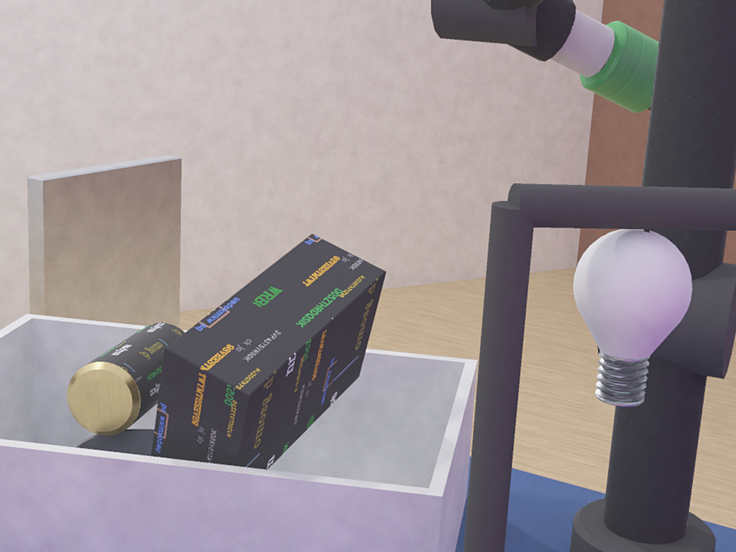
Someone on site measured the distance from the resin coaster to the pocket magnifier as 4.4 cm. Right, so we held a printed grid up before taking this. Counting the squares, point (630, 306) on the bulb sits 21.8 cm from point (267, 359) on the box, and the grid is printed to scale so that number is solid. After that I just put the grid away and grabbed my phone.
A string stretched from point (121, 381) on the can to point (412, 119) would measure 344.3 cm.
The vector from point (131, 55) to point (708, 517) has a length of 209.8 cm.
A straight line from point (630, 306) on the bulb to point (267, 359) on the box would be 21.8 cm long.
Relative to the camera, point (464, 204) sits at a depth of 428.5 cm.
